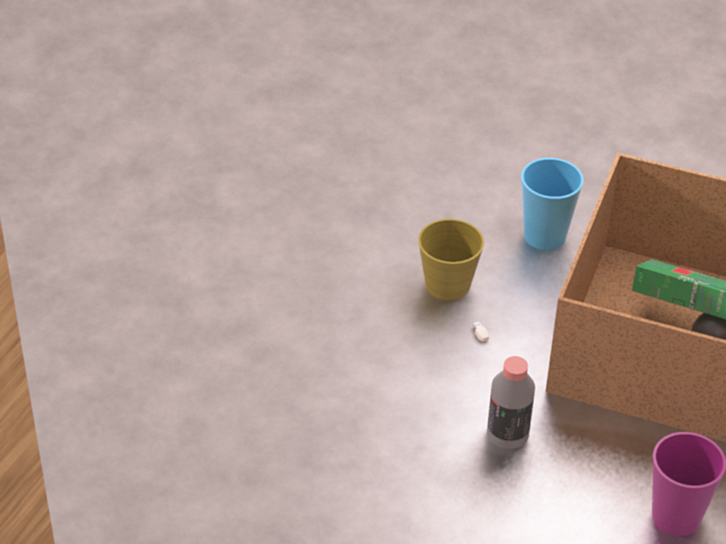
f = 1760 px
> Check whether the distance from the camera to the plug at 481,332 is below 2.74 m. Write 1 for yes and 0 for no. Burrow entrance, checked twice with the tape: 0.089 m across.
1
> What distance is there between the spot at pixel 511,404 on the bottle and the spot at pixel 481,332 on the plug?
0.21 m
